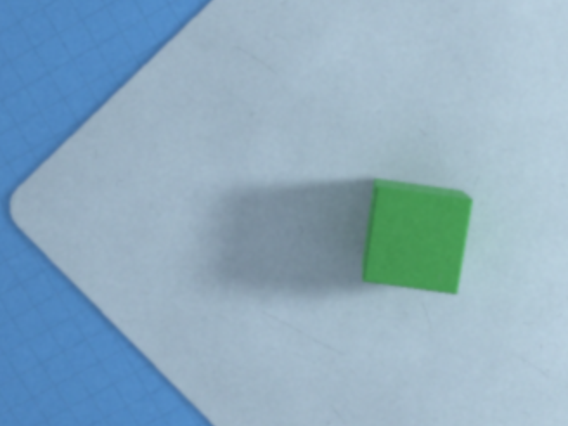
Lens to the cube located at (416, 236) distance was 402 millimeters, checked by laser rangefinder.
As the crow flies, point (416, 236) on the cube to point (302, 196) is 68 millimeters.
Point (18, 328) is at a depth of 466 millimeters.
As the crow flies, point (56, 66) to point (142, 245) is 90 millimeters.
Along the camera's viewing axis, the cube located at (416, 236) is 402 millimeters out.
